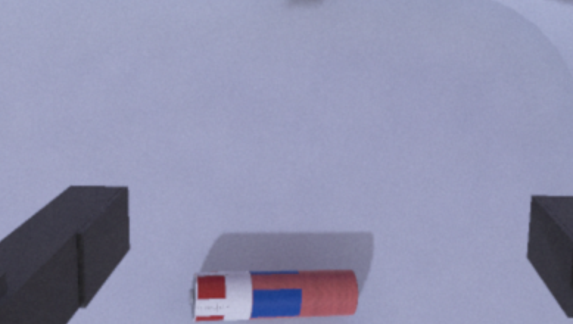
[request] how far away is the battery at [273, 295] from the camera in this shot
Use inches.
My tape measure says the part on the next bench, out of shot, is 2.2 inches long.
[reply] 8.6 inches
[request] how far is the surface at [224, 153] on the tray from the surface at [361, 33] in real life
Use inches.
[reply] 3.2 inches
